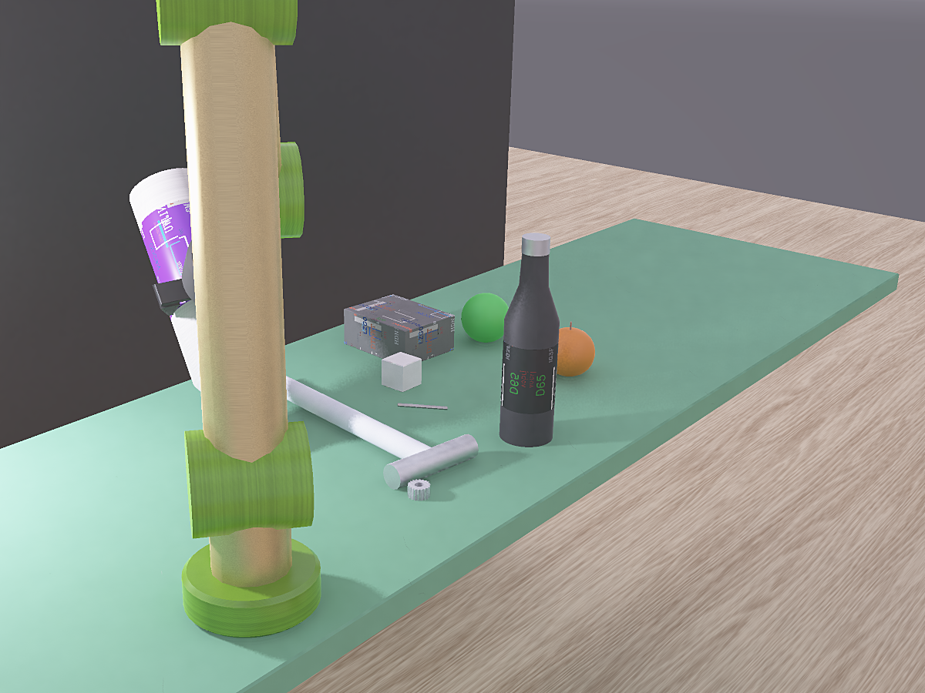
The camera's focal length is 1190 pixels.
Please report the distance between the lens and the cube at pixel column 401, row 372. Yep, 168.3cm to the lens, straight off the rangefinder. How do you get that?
Distance ≈ 168.3 cm (given)
No estimate is needed, so the answer is 168.3 cm.
